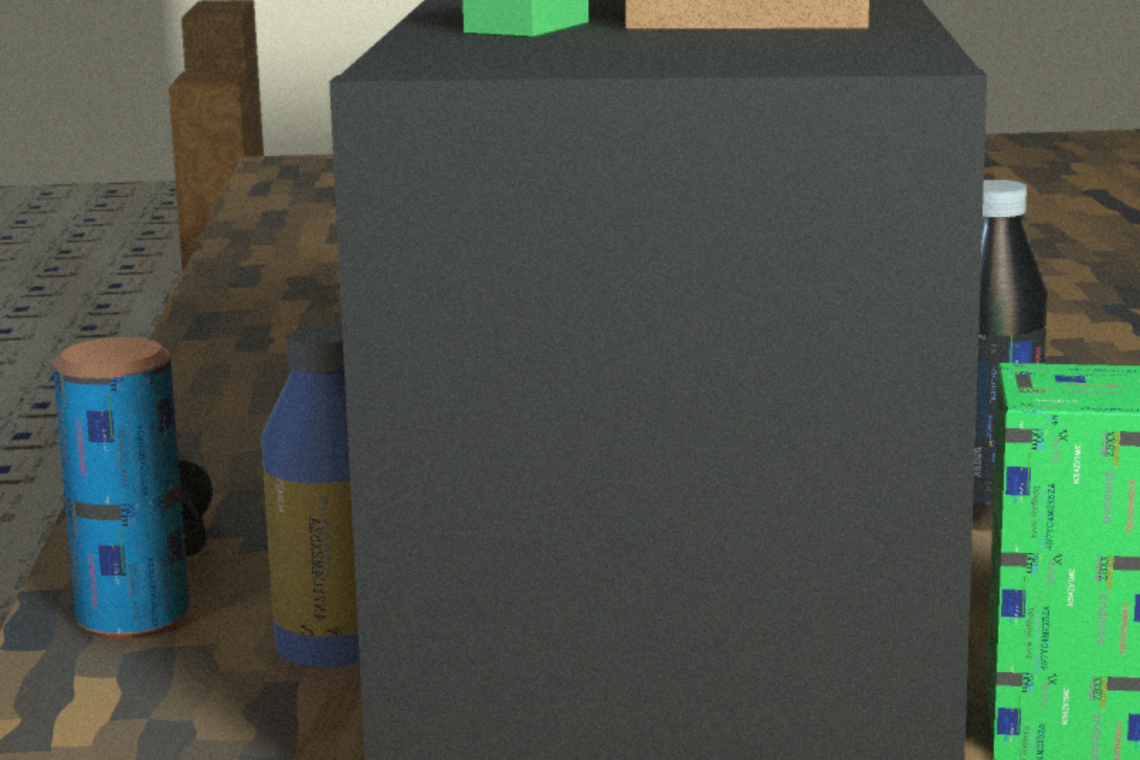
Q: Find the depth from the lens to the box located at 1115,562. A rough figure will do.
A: Roughly 31 inches.
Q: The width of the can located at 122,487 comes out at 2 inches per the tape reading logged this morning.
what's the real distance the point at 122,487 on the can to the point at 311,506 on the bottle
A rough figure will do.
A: It comes to 4 inches.
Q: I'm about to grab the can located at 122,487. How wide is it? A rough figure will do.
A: I'll go with the given 2 inches.
